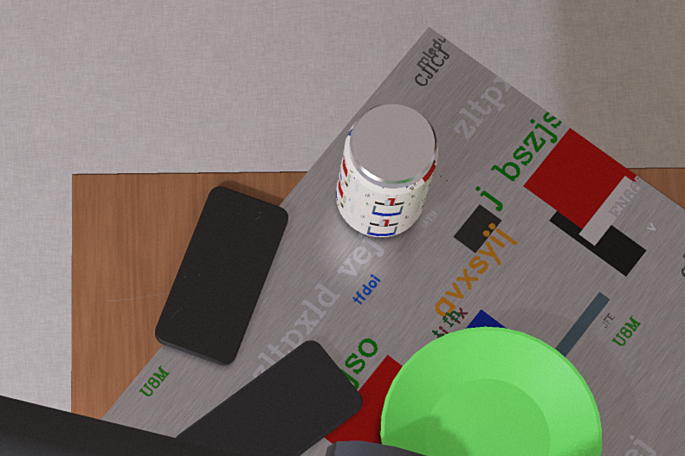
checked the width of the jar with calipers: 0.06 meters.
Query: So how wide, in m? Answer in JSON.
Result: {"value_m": 0.06}
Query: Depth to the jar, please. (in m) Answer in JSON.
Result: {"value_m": 1.45}
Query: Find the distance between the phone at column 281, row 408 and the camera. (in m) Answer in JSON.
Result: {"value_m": 1.51}
